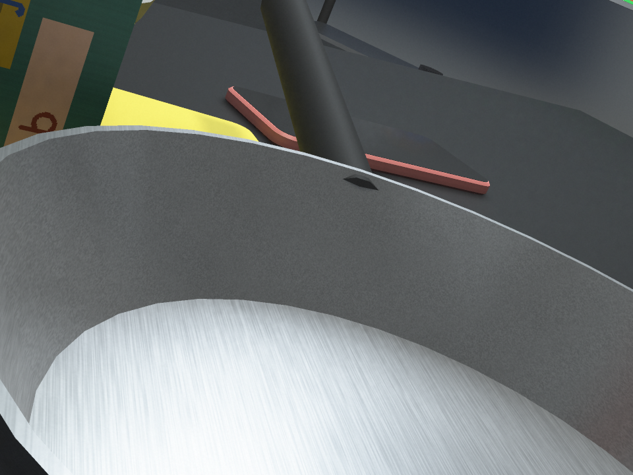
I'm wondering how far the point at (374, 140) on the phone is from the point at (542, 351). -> 0.261 meters.
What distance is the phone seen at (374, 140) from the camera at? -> 0.555 meters.
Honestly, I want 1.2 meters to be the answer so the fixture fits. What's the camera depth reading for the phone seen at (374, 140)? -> 0.555 meters.
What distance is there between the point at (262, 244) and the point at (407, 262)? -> 0.051 meters.
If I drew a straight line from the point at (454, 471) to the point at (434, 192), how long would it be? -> 0.298 meters.
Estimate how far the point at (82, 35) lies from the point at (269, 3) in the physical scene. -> 0.186 meters.
